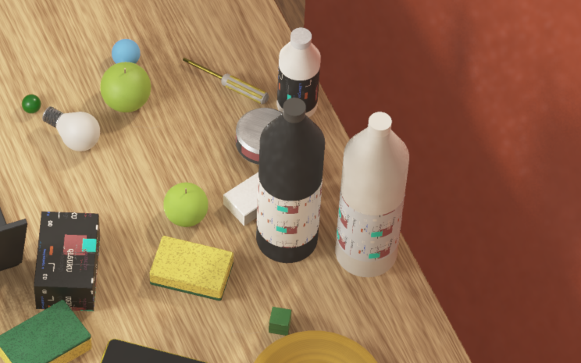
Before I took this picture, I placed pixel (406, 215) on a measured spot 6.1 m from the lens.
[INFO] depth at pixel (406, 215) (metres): 6.1
